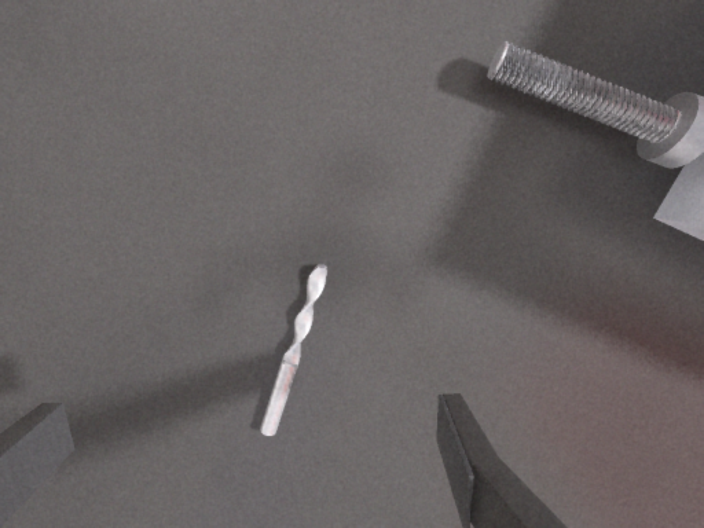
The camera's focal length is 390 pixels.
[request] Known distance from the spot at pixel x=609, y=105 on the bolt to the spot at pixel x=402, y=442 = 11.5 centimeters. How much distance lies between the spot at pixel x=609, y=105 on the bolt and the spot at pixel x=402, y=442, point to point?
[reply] 11.5 centimeters
